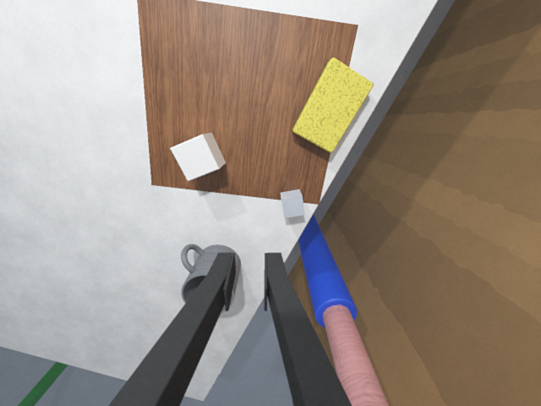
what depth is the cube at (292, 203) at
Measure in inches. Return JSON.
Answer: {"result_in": 13.9}
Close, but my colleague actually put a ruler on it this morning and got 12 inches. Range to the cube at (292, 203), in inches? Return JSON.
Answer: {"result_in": 12}
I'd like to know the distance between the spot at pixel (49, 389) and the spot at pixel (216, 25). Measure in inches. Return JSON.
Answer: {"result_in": 88.6}
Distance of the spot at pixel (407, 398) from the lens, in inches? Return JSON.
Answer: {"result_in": 13.6}
